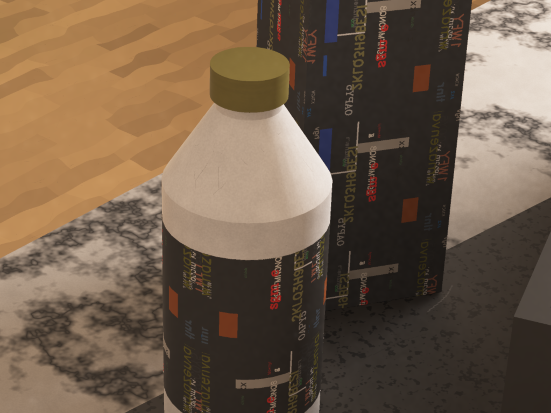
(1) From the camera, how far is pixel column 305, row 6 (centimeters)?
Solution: 63.1 cm from the camera.
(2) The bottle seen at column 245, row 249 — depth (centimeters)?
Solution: Roughly 56.7 cm from the viewpoint.
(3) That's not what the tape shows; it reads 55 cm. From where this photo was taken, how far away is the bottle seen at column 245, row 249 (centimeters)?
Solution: No need to estimate: it's 55 cm.
